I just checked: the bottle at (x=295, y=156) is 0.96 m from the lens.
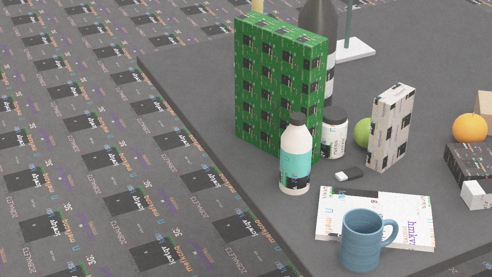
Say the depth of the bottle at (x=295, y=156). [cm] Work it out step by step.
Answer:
Depth ≈ 96.0 cm, as given
Answer: 96.0 cm
